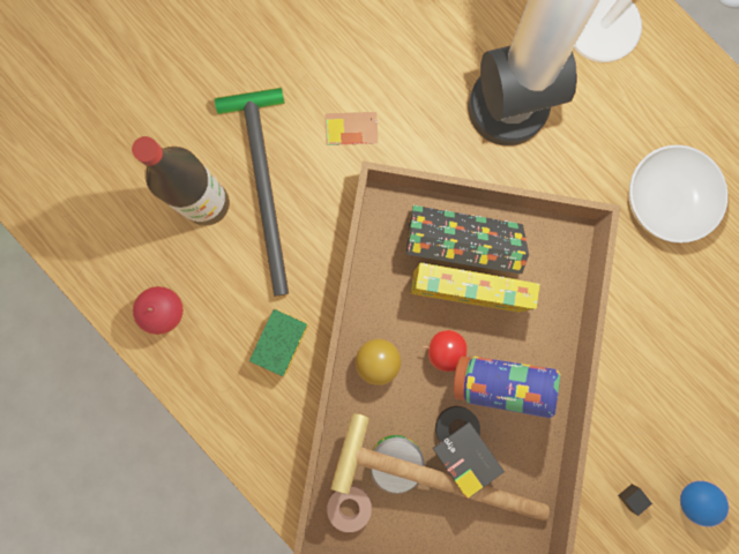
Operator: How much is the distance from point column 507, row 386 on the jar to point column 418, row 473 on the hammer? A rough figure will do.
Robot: approximately 7 in
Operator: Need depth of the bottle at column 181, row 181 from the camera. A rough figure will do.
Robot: approximately 32 in
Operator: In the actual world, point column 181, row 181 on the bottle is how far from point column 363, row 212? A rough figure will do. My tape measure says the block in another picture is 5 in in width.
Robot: approximately 12 in
